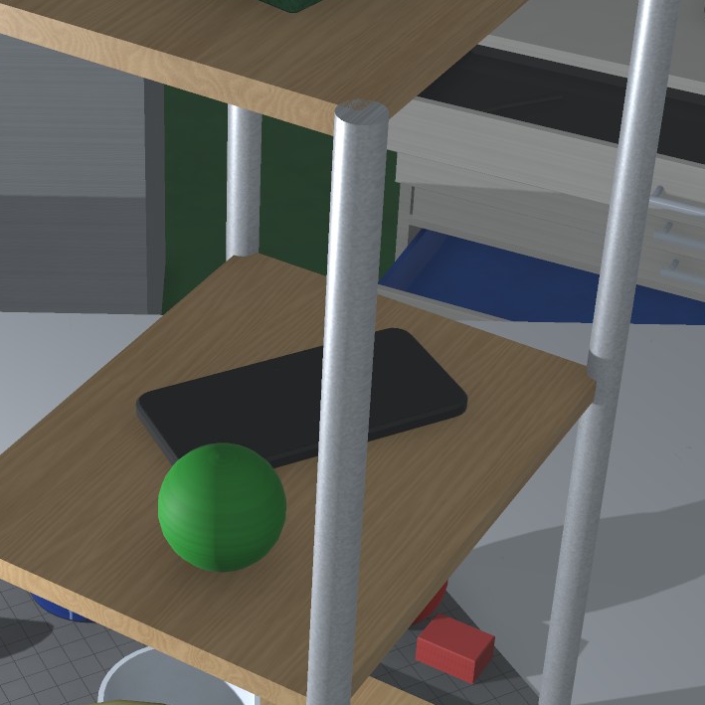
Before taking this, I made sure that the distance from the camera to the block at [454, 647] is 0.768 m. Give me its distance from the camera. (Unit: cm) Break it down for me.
Depth ≈ 76.8 cm (as stated)
Answer: 76.8 cm
